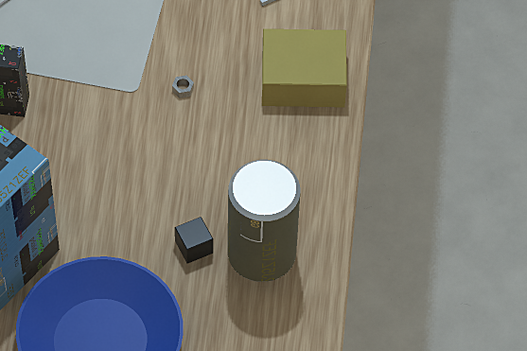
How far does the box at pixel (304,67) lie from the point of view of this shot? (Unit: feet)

7.3 ft

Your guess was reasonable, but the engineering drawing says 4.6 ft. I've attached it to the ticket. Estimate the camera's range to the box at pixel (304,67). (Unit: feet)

4.6 ft

